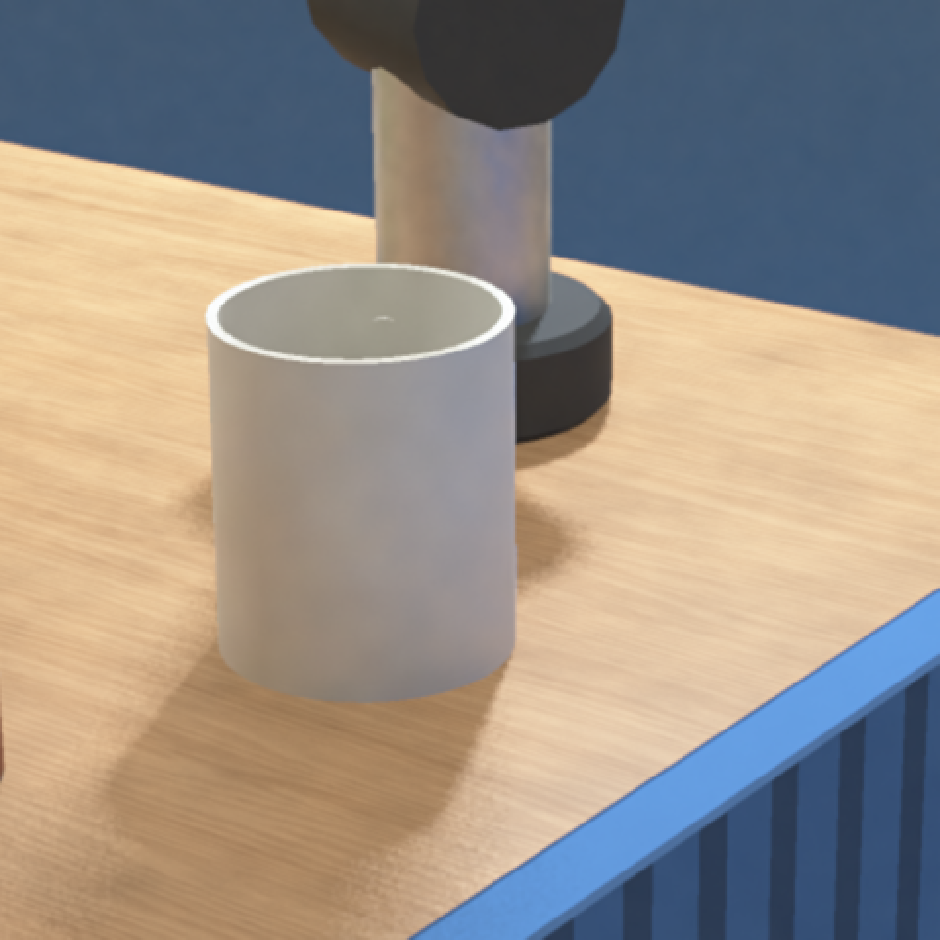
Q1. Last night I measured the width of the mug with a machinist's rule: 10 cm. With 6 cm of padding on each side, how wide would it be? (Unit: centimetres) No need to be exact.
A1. 22 cm

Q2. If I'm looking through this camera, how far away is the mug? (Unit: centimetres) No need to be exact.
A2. about 113 cm

